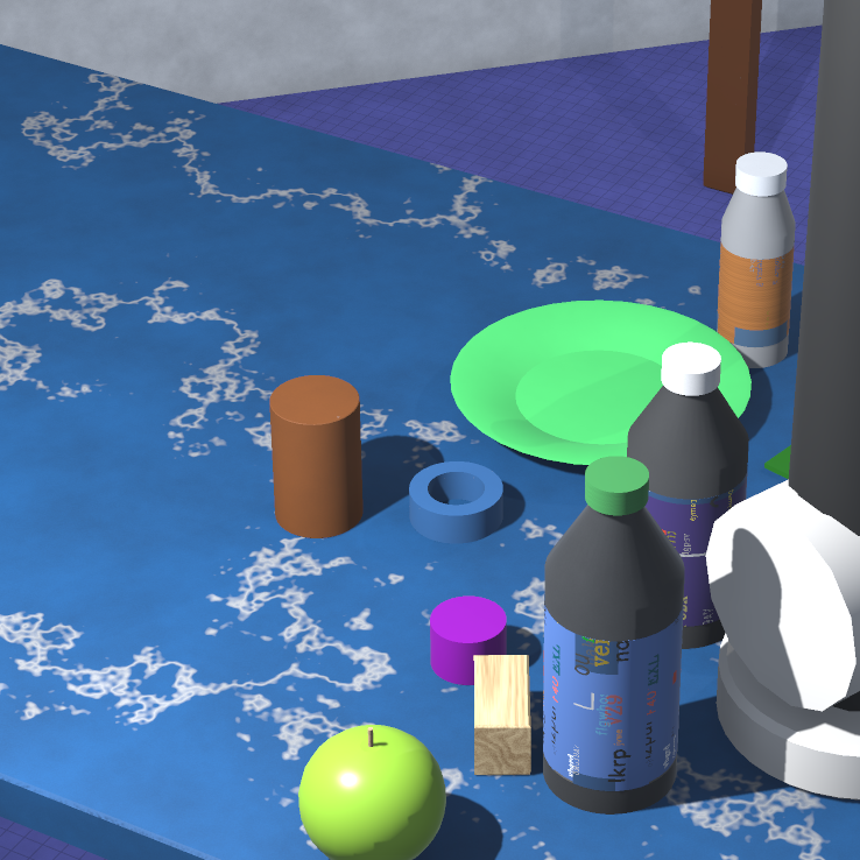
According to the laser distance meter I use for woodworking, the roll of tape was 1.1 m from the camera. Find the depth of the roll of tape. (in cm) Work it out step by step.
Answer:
Depth = 110.0 cm (from the question)
Answer: 110.0 cm
